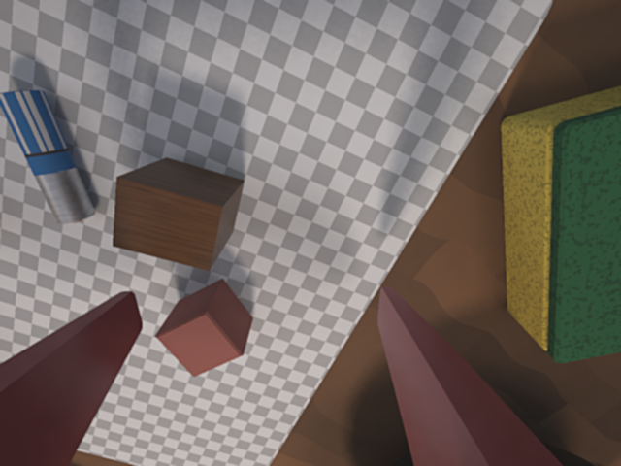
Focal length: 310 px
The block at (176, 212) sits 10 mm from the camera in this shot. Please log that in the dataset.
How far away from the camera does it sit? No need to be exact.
About 10 centimeters, going by the photo. Is 10 mm a typo?
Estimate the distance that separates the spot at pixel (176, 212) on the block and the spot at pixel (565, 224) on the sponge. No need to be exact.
About 13 centimeters
